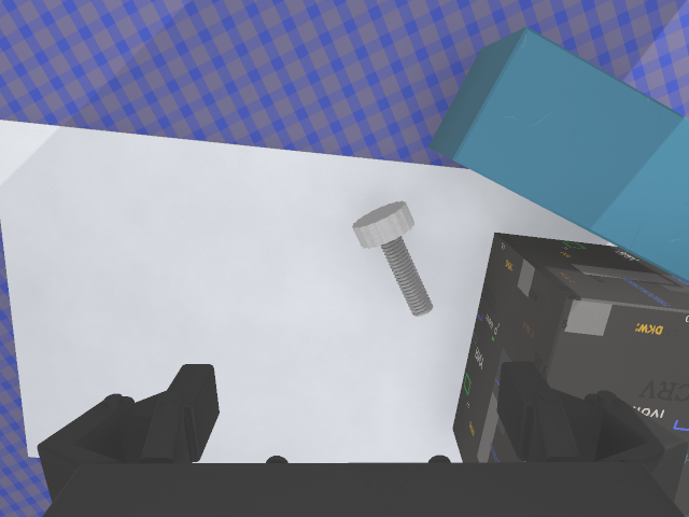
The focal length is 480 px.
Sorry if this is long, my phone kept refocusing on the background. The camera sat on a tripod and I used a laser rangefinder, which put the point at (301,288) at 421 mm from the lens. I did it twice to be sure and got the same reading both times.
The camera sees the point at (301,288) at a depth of 421 mm.
